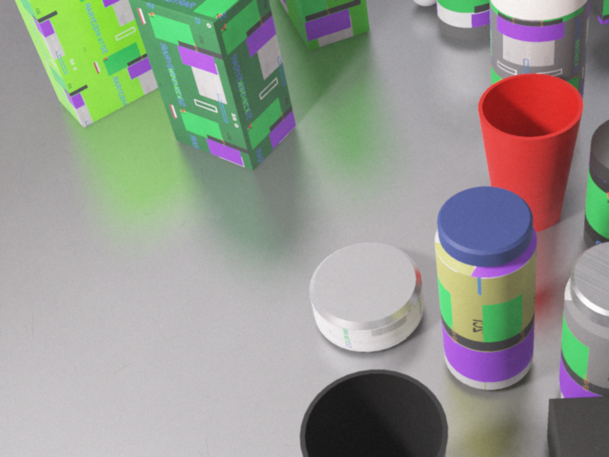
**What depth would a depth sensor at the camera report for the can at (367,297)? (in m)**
0.694 meters.

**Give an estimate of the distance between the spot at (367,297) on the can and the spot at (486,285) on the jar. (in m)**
0.136 meters.

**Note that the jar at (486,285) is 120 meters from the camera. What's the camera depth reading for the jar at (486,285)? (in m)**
That 120 meters doesn't fit this picture. I'd estimate 0.575 meters.

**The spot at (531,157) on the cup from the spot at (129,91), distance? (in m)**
0.444 meters.

